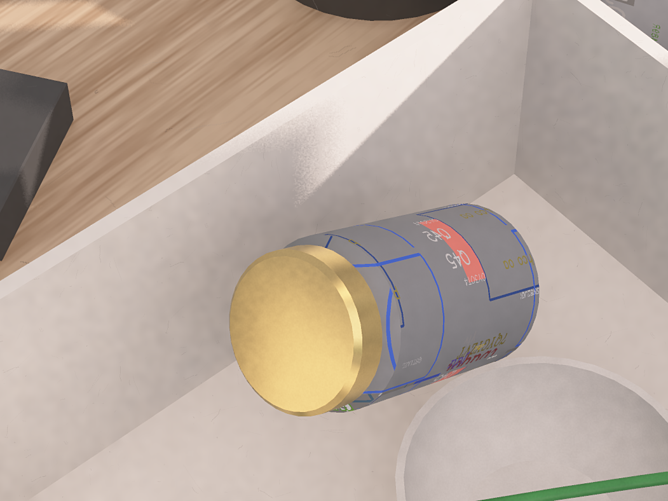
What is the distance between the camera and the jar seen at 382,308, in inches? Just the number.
24

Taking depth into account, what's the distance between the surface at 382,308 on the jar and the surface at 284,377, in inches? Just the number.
1.6

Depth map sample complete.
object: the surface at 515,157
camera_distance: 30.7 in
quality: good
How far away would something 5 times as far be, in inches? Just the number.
153.5

